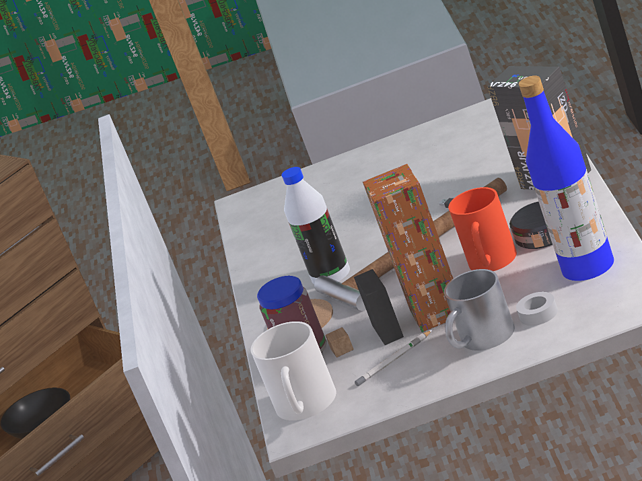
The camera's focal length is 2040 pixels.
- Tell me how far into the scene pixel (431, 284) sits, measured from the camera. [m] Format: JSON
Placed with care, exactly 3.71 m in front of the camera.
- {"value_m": 3.71}
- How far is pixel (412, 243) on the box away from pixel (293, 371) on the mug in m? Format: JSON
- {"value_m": 0.32}
